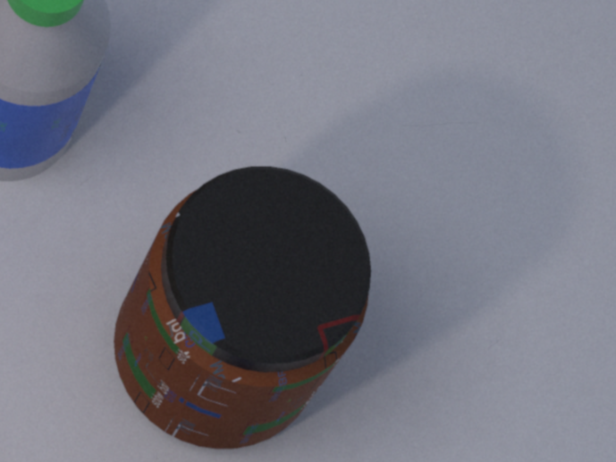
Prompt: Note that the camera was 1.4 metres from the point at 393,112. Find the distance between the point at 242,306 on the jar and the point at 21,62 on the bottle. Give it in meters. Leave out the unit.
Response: 0.129

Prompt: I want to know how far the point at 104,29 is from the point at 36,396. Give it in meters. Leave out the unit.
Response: 0.159

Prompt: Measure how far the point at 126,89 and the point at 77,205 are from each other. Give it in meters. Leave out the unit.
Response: 0.058

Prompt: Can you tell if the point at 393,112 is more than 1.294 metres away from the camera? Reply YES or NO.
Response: YES

